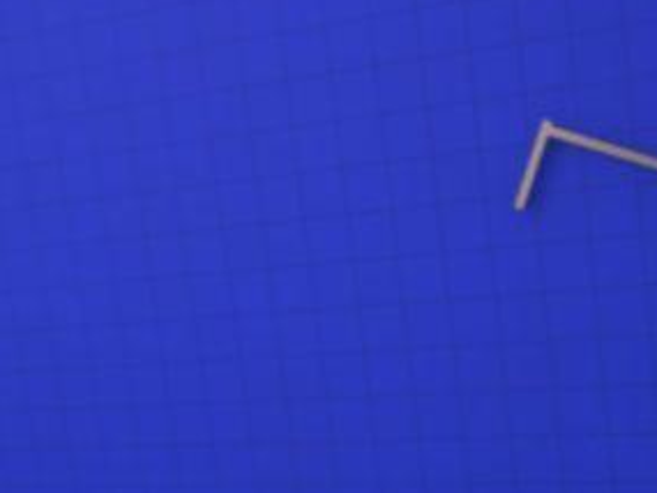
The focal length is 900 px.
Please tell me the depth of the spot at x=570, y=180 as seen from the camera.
Roughly 18.8 cm

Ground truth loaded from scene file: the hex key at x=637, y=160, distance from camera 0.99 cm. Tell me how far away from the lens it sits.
Roughly 18 cm. The 0.99 cm figure must have the wrong number or unit.

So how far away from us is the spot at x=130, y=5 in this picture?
Roughly 22 cm

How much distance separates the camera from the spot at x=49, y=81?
Roughly 23 cm

